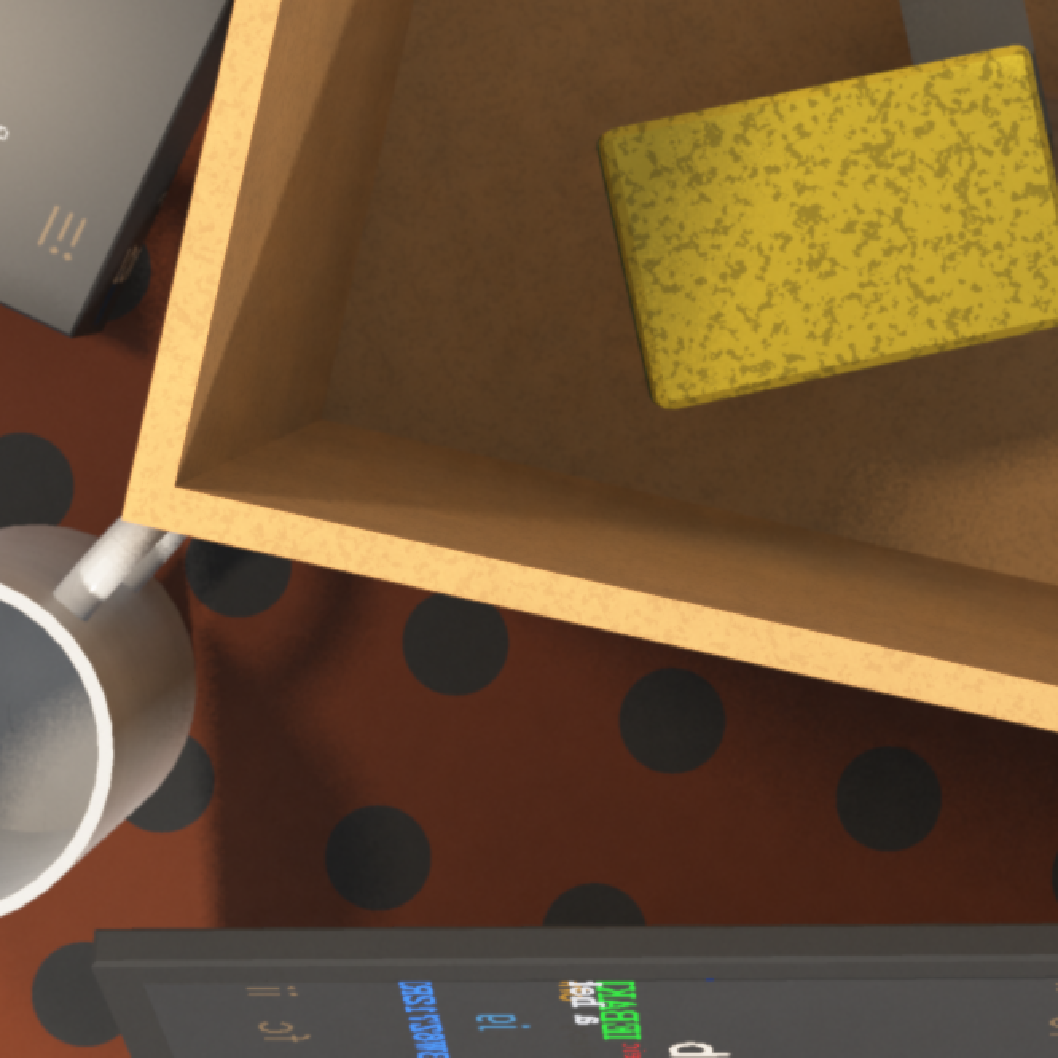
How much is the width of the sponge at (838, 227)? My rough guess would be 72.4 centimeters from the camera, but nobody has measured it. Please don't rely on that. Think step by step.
Distance from the camera ≈ 85.8 cm
Endpoints: (810, 88), (869, 366)
Span in pixels = sqrt((869 - 810)^2 + (366 - 88)^2) = 284 px
Focal length ≈ 3980 px
Real span = distance from the camera * span in pixels / focal length = 85.8 * 284 / 3980 = 6.1 cm
